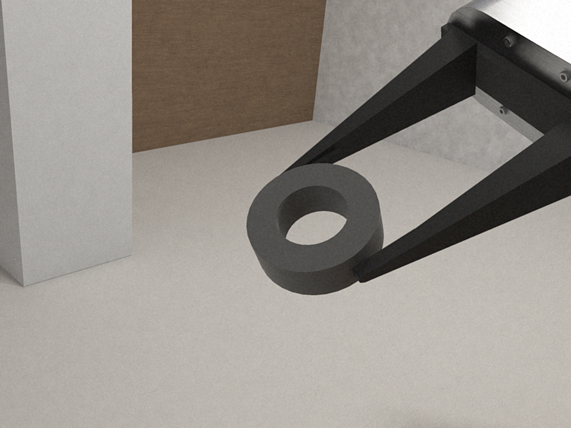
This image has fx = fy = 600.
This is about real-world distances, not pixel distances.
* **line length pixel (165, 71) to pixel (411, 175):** 141.1 cm
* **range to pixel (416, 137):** 369 cm
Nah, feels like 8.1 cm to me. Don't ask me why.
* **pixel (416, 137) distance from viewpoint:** 369 cm
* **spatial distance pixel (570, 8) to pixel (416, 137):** 350.5 cm
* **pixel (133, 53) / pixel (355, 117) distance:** 284.6 cm
